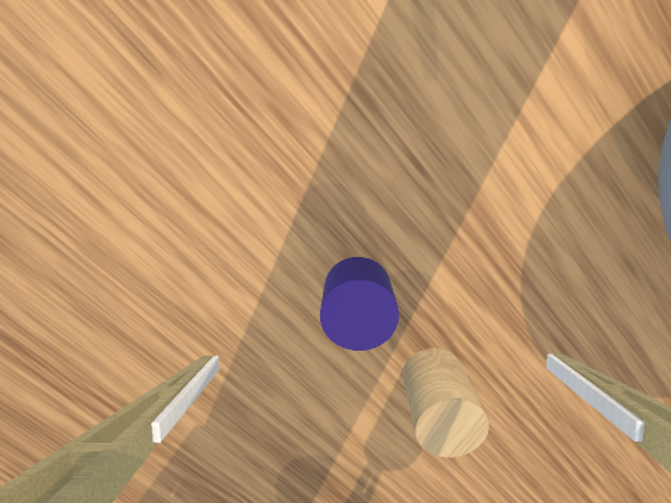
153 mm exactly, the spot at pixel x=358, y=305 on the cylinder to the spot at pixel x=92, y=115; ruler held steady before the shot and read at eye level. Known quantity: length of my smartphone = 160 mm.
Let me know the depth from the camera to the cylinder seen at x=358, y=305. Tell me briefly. Depth: 157 mm.
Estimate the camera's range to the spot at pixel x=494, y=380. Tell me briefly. Depth: 205 mm.
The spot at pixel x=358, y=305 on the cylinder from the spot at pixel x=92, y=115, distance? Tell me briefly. No need to estimate: it's 153 mm.
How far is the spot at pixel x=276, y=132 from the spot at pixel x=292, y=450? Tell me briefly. It comes to 196 mm.
